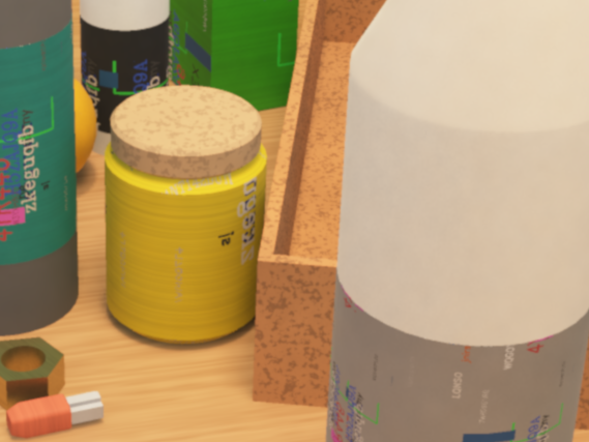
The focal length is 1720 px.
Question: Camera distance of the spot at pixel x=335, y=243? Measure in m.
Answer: about 0.9 metres

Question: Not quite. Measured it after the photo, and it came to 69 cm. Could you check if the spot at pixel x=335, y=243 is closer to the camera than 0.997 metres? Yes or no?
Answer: yes

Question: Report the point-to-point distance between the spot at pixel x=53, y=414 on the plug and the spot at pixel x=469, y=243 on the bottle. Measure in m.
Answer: about 0.213 metres

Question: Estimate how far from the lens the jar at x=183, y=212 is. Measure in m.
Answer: about 0.595 metres

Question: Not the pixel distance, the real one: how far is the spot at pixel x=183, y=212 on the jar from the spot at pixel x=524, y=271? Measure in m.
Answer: about 0.203 metres

